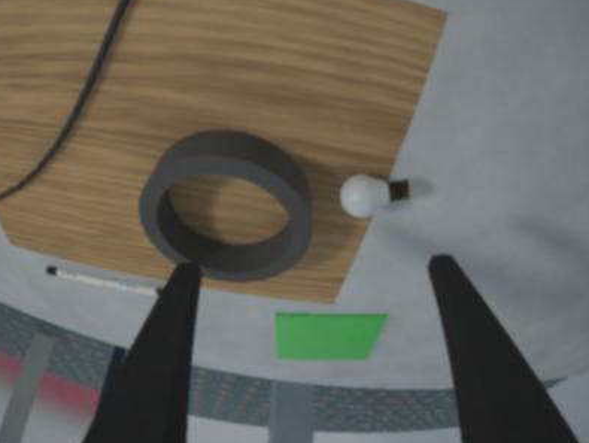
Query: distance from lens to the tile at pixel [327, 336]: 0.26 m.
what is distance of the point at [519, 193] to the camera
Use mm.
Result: 159 millimetres
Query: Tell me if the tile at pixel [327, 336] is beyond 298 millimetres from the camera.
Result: no
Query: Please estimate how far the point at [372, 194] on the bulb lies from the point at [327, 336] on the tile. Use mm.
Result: 155 millimetres
